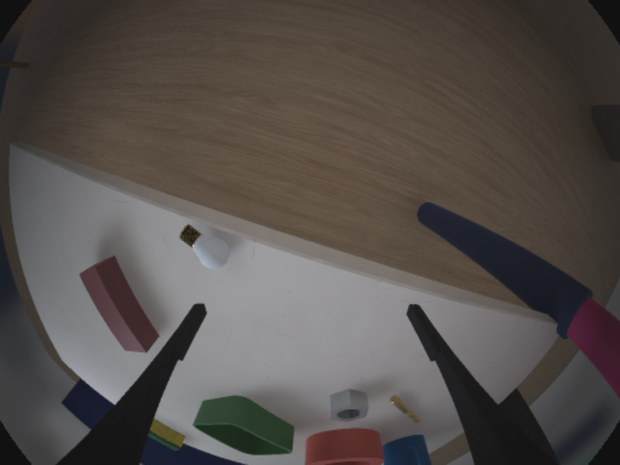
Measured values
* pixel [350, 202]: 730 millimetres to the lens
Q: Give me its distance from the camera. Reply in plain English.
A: Using the given value, 730 millimetres.
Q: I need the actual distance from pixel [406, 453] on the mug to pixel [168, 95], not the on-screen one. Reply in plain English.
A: Straight line: 1168 millimetres.
